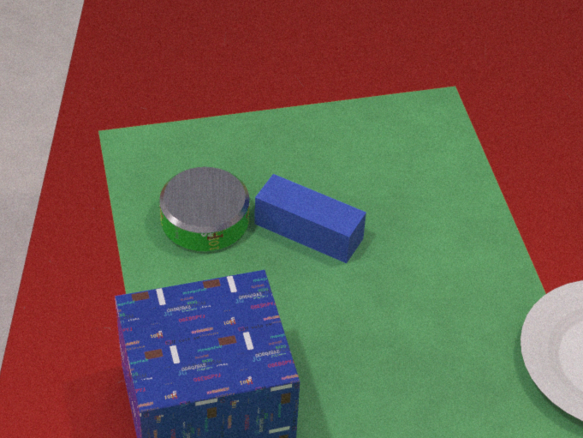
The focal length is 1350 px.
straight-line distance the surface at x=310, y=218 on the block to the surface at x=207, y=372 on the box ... 0.241 meters
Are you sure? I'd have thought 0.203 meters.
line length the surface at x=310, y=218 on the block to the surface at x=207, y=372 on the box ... 0.241 meters
